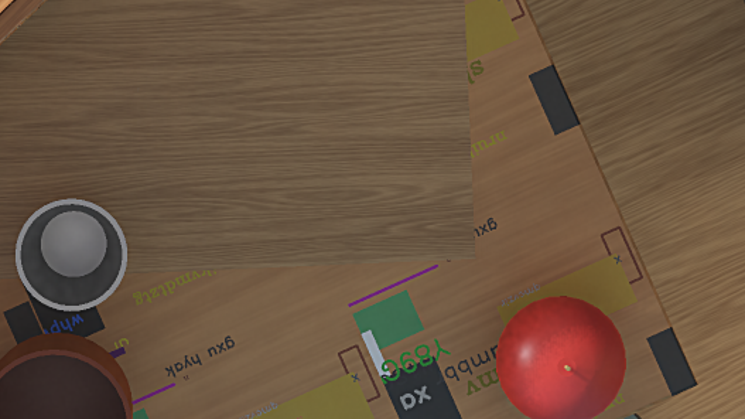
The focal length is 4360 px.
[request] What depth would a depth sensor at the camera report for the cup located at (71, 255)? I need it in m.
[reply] 2.64
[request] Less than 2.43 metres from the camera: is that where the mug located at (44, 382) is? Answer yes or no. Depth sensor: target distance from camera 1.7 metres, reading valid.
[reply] Yes.
